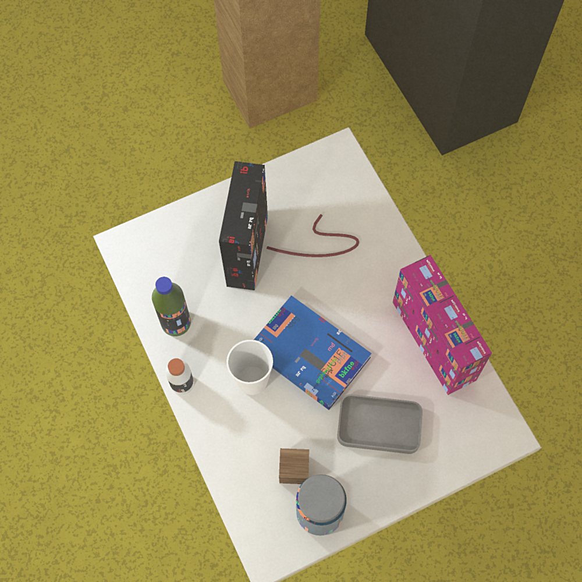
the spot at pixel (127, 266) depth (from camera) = 1.95 m.
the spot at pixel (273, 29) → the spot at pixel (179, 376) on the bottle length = 1.34 m.
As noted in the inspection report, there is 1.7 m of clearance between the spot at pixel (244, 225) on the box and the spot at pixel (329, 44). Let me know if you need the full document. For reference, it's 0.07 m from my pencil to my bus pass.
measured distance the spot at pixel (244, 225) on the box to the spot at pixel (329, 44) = 1.7 m.
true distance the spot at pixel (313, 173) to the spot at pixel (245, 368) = 0.45 m.
